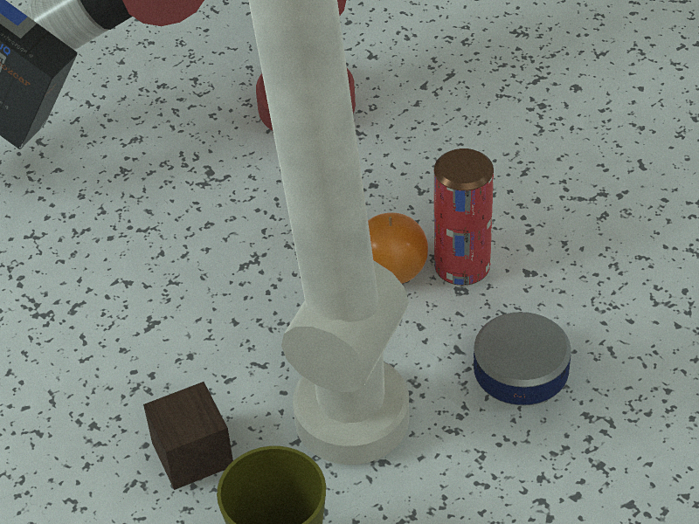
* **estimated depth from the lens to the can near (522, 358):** 1.37 m.
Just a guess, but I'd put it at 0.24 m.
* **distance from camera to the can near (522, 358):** 1.37 m.
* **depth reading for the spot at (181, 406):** 1.33 m.
